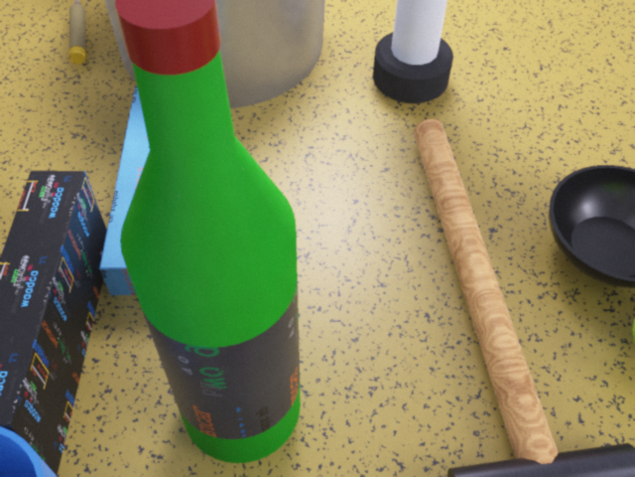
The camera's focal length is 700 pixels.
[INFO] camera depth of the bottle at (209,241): 267mm
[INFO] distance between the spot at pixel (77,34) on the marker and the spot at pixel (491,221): 417mm
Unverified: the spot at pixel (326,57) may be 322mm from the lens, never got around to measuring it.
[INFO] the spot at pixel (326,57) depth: 662mm
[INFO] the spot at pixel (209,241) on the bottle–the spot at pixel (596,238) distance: 366mm
